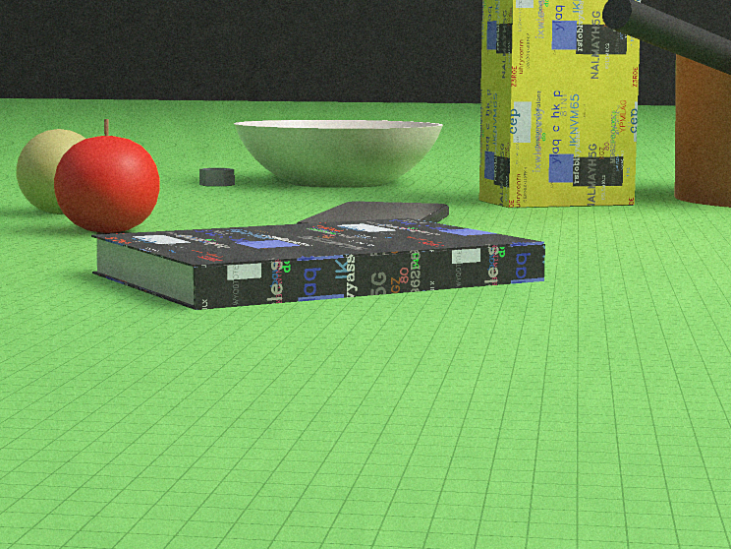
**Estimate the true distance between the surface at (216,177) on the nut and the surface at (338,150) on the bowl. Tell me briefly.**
~4.5 inches

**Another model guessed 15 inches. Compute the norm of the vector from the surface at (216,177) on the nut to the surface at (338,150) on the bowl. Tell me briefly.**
Straight line: 4.5 inches.

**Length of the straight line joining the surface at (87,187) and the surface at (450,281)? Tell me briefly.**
Estimated: 10.9 inches.

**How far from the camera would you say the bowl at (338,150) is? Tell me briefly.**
The camera is 47 inches from the bowl at (338,150).

